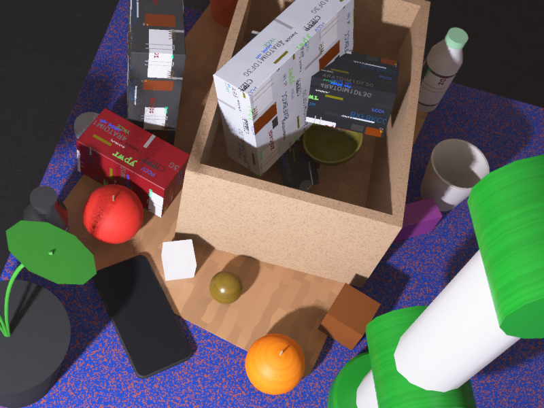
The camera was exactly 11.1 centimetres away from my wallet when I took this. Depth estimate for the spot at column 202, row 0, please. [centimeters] 213.7 centimetres
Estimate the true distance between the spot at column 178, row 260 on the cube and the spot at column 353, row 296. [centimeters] 22.5 centimetres
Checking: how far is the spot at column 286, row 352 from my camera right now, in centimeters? 93.5 centimetres
